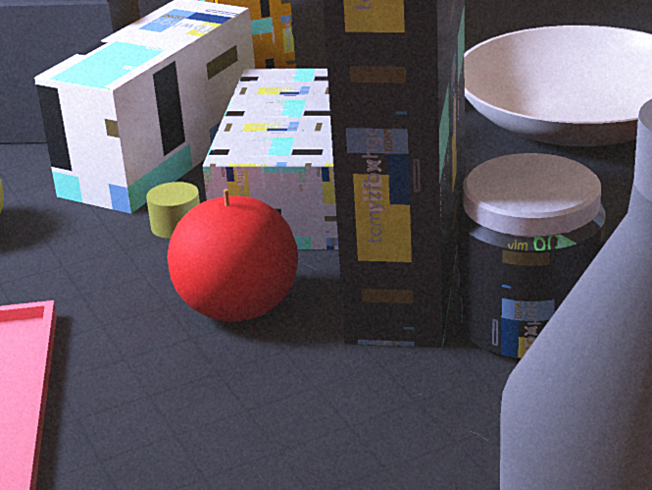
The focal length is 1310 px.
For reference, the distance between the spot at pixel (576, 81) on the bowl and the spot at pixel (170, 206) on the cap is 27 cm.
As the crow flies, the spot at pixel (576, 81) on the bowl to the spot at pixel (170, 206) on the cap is 27 cm.
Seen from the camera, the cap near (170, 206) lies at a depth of 62.7 cm.
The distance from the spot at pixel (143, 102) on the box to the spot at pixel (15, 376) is 17.1 cm.
